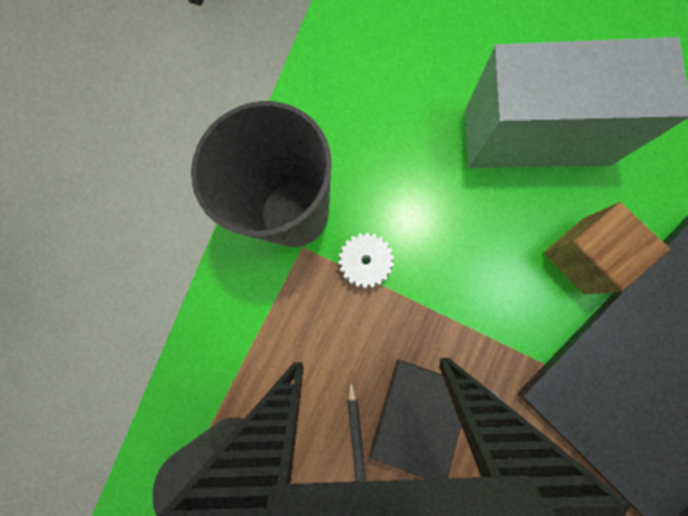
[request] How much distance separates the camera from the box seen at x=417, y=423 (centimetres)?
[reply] It's 23.4cm away.
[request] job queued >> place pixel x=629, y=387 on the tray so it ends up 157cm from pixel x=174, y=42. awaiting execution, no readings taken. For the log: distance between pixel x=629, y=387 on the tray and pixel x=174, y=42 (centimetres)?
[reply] It's about 164.7cm.
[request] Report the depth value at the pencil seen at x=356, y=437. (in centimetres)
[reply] Depth: 24.8cm.
